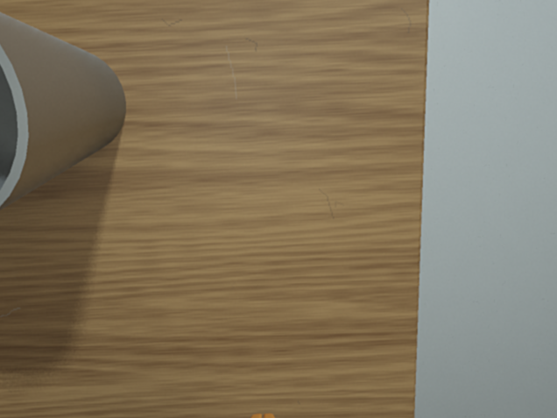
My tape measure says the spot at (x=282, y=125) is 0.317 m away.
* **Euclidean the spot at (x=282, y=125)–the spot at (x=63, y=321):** 0.246 m.
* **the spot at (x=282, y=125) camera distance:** 0.317 m.
